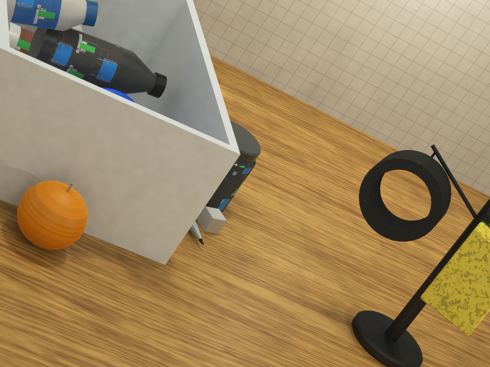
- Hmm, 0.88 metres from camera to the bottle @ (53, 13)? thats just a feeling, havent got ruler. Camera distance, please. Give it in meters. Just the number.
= 1.72
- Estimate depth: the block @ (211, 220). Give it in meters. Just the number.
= 1.83
